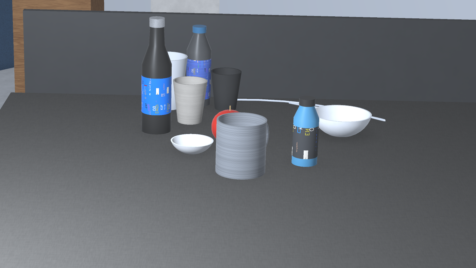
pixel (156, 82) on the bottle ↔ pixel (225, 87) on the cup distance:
0.23 meters
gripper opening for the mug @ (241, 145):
0.09 meters
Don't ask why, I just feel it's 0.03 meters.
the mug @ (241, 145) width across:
0.09 meters
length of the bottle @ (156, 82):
0.24 meters
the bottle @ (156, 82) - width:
0.06 meters
